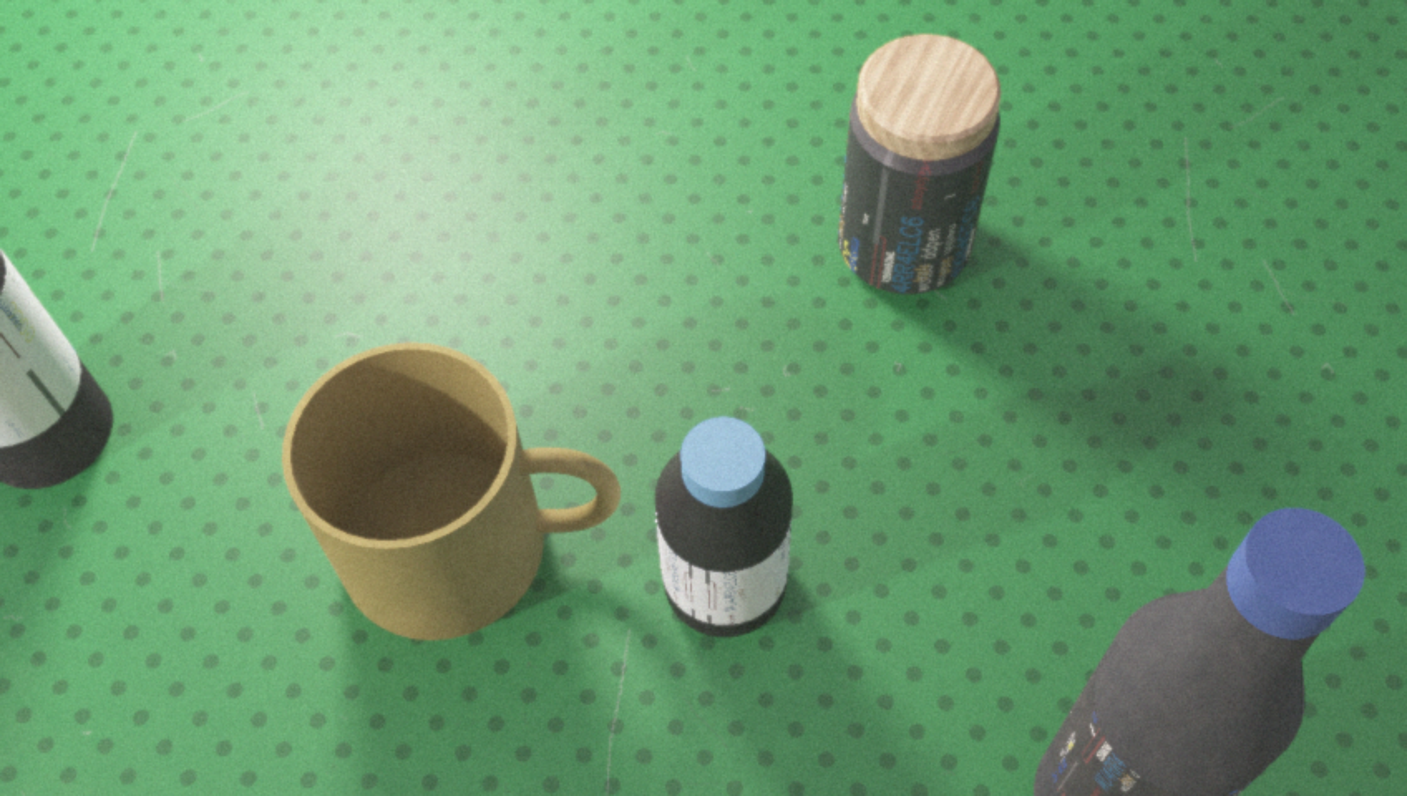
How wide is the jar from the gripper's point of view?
About 2.4 inches.

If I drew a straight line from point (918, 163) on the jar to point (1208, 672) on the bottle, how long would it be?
Roughly 10.5 inches in a straight line.

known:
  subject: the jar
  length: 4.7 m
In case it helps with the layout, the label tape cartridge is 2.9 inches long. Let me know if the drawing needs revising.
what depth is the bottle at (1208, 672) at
About 16.8 inches from the camera.

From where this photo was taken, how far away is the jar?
Roughly 24.4 inches.

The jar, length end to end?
4.7 m can't be right. It looks like about 4.7 inches.

